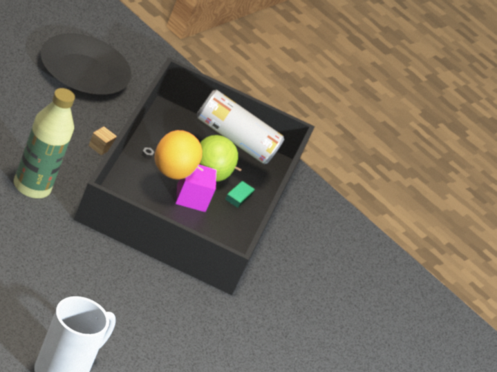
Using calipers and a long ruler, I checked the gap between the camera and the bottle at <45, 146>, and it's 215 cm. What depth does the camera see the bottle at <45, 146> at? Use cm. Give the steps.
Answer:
Depth = 215.0 cm (as stated)
No estimate is needed, so the answer is 215.0 cm.
